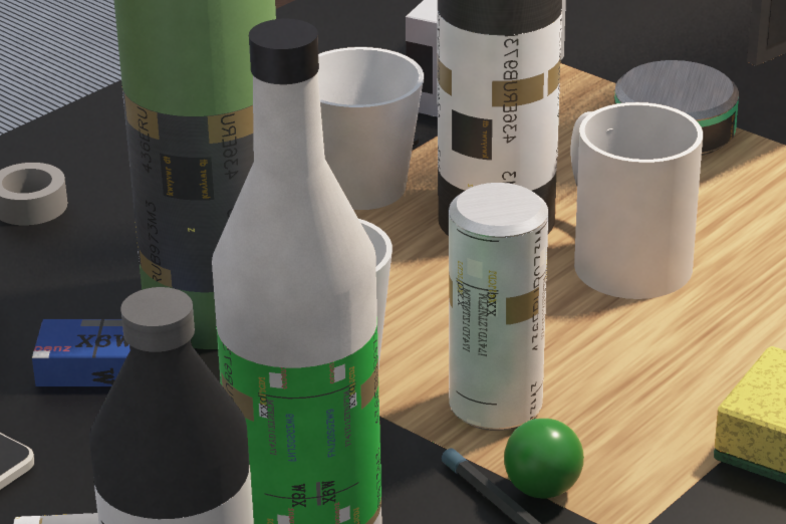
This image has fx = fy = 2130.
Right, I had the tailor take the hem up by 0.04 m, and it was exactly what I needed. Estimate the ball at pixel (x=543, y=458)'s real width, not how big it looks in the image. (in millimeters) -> ~42mm.
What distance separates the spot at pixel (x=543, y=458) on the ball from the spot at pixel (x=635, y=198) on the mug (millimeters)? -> ~217mm.
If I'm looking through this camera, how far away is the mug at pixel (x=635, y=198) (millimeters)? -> ~1267mm.
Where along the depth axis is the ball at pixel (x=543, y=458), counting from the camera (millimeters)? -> ~1117mm.
